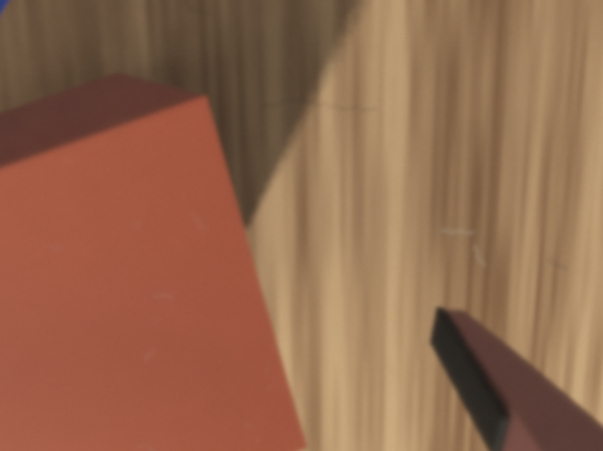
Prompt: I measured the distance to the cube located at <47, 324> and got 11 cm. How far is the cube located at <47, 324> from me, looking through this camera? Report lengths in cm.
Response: 11 cm

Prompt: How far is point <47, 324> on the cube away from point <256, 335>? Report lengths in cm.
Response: 3 cm

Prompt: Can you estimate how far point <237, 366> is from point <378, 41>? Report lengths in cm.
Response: 9 cm

